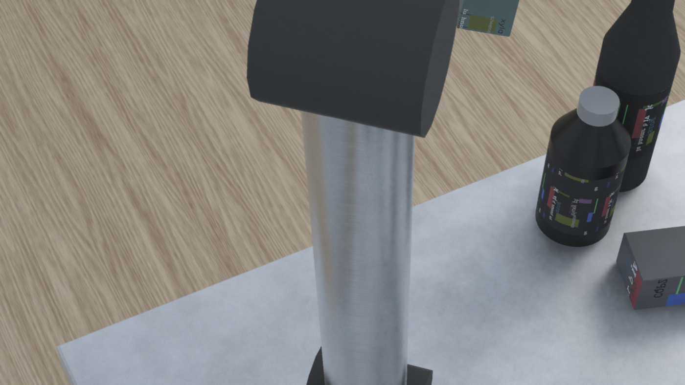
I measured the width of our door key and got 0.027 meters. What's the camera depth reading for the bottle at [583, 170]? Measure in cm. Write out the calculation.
True size ≈ 6.0 cm
Endpoints: (546, 156), (623, 175)
Apparent size = √((623 − 546)² + (175 − 156)²) = 79 px
Focal length ≈ 1350 px
Distance from the camera = focal length × true size ÷ apparent size = 1350 × 6.0 ÷ 79 = 102.5 cm
